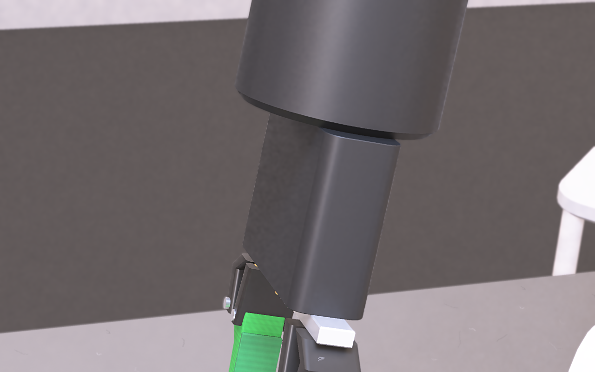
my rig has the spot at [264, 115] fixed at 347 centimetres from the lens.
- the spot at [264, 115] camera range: 347 centimetres.
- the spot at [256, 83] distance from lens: 62 centimetres.
